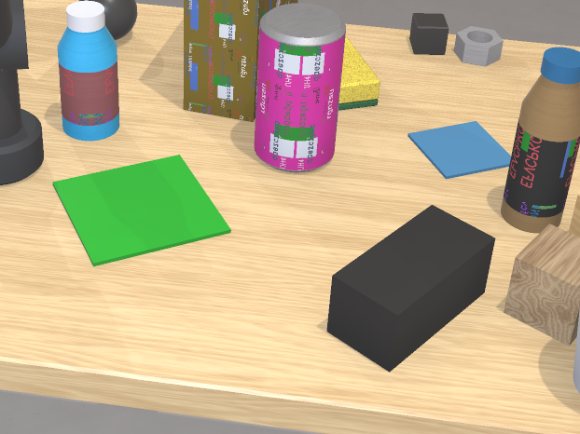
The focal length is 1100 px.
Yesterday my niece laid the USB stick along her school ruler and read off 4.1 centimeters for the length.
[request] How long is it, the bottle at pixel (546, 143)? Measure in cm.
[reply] About 14.4 centimeters.
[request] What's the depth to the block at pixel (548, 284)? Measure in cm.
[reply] Roughly 71.7 centimeters from the viewpoint.
